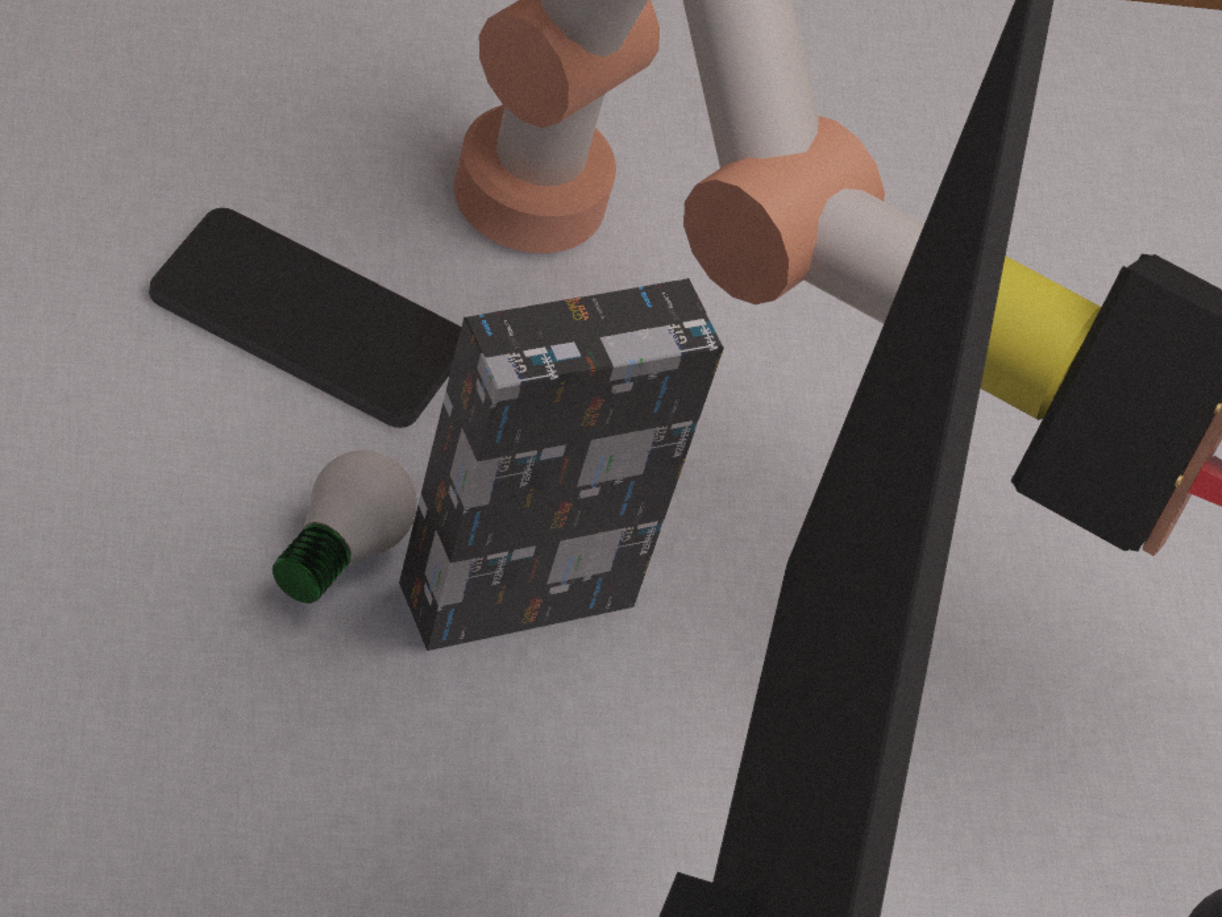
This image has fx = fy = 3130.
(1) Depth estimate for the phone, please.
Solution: Around 1.48 m.
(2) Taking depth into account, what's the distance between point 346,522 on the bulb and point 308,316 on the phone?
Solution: Around 0.15 m.
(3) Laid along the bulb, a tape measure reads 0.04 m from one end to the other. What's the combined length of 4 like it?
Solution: 0.16 m.
